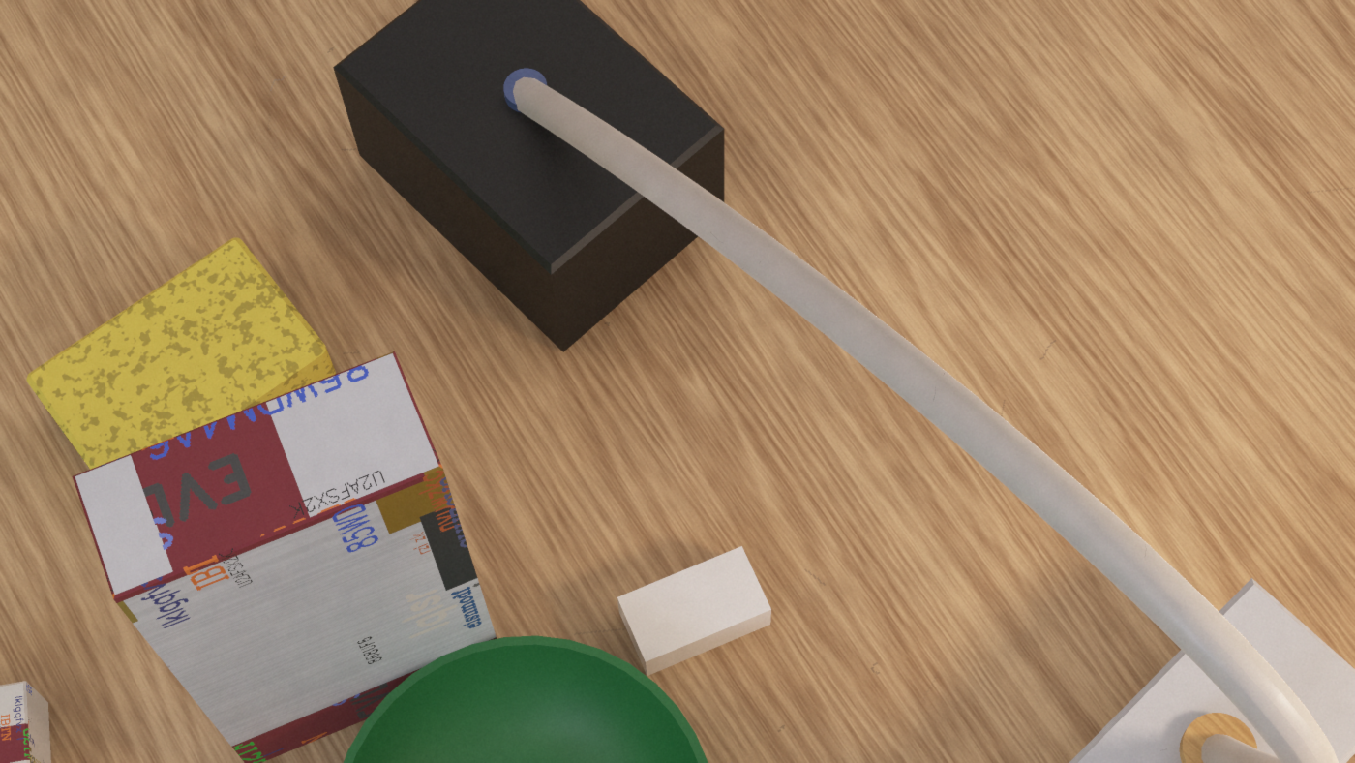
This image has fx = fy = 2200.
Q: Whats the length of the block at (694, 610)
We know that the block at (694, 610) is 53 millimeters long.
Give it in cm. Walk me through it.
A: Real size = 5.3 cm (given)
No estimate is needed, so the answer is 5.3 cm.
